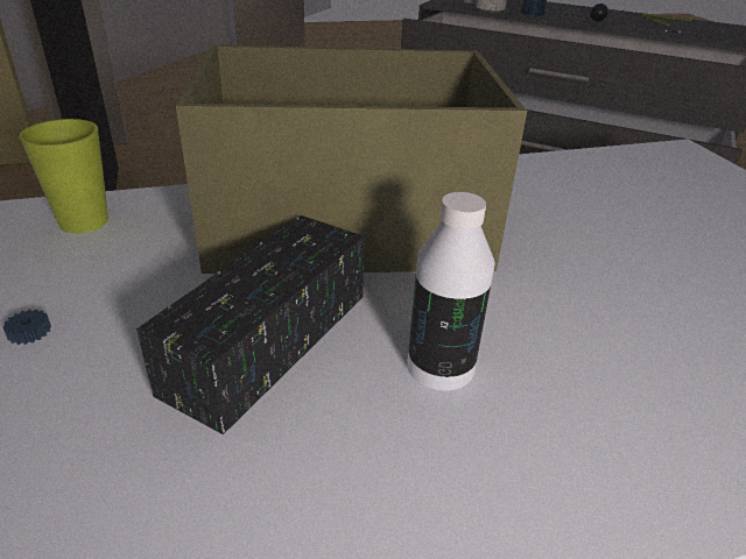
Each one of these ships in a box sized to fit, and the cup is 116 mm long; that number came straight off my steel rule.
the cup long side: 116 mm
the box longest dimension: 203 mm
